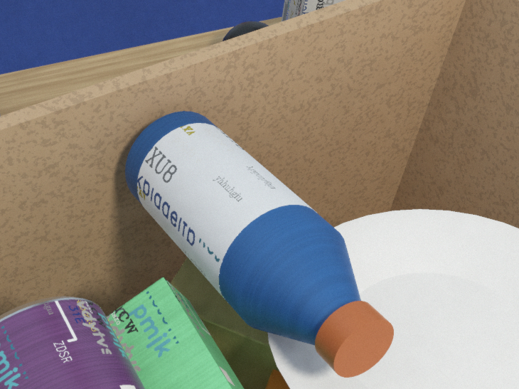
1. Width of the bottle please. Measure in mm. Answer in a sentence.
The bottle has a width of 56 millimetres.
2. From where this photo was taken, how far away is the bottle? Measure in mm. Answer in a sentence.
The bottle has a depth from the camera of 365 millimetres.
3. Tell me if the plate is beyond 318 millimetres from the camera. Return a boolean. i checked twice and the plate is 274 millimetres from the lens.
false
